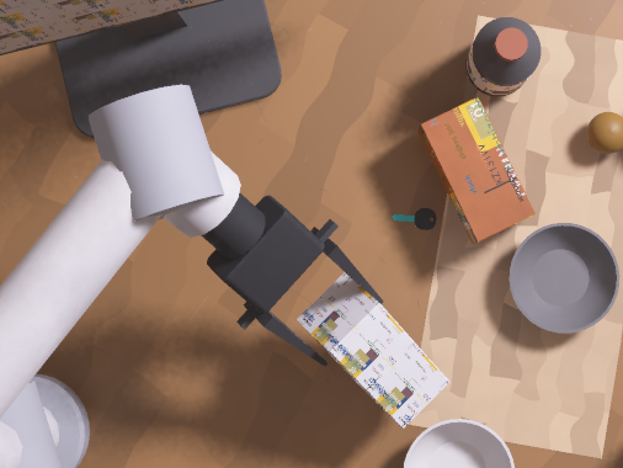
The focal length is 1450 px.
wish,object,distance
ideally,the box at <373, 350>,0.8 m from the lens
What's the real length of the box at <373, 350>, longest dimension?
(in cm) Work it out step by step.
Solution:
Distance: about 138.5 cm
Edges: (322, 295), (427, 404)
Span in pixels = sqrt((427 - 322)^2 + (404 - 295)^2) = 151 px
Real span = distance * span in pixels / focal length = 138.5 * 151 / 1450 = 14.4 cm
